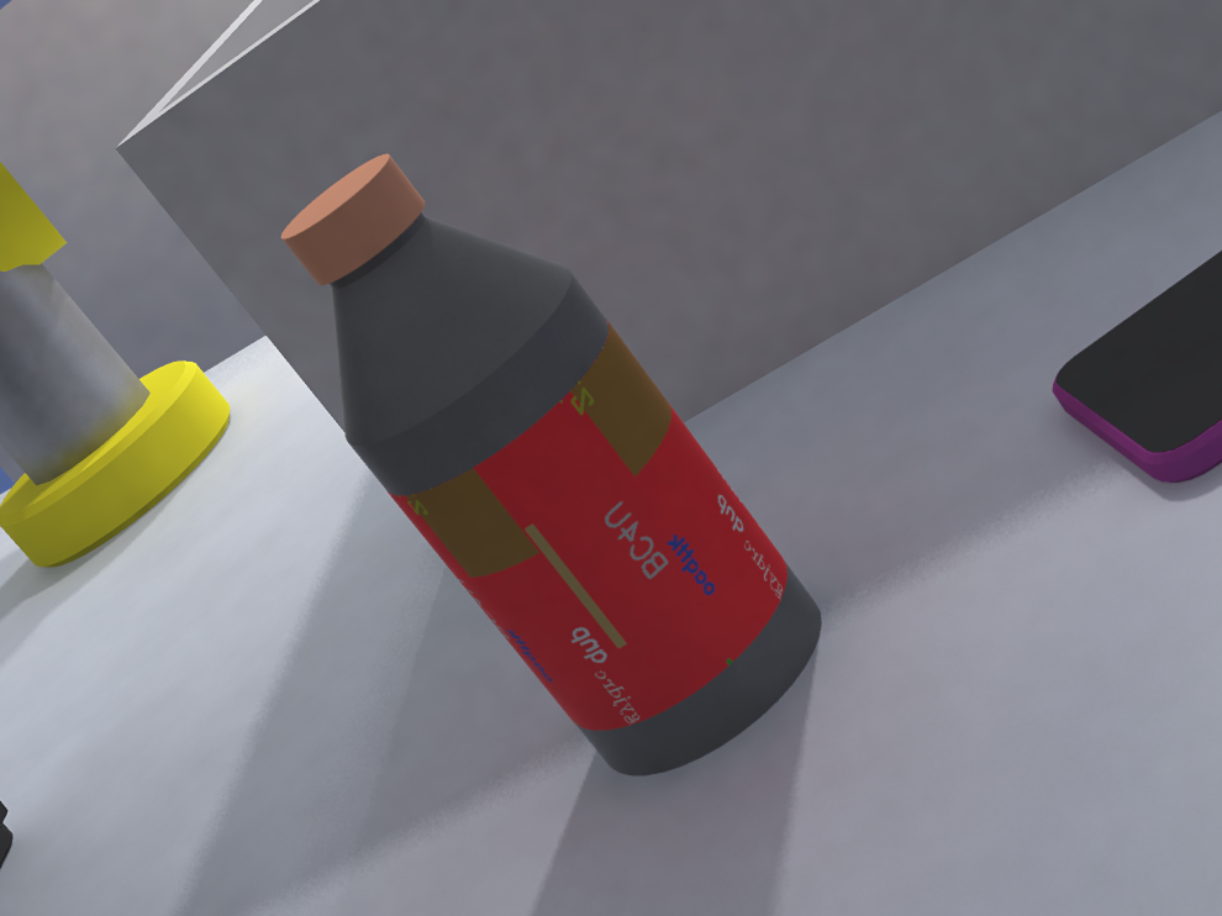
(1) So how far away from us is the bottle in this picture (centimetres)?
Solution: around 45.4 cm
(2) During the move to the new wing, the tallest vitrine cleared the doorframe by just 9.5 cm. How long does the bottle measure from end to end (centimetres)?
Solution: around 15.3 cm
